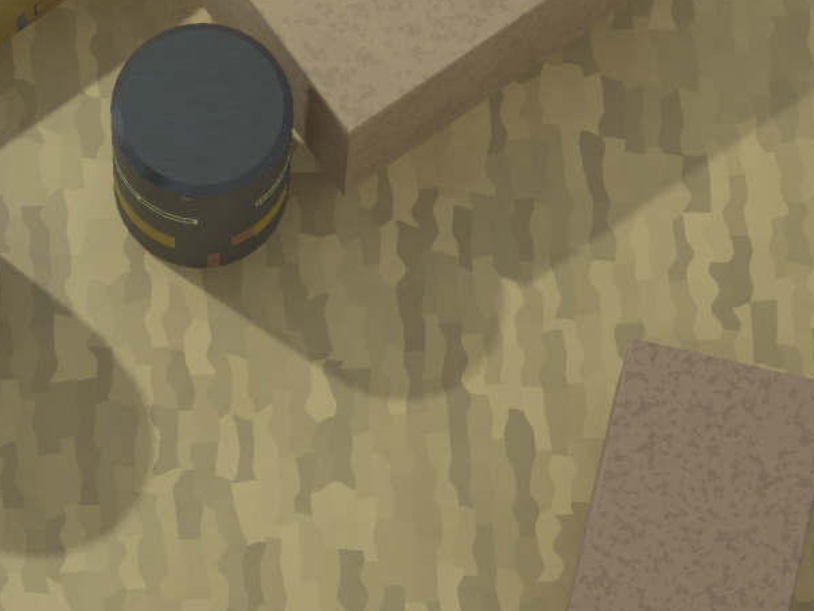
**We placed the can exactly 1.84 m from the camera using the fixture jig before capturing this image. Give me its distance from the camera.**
No need to estimate: it's 1.84 m.

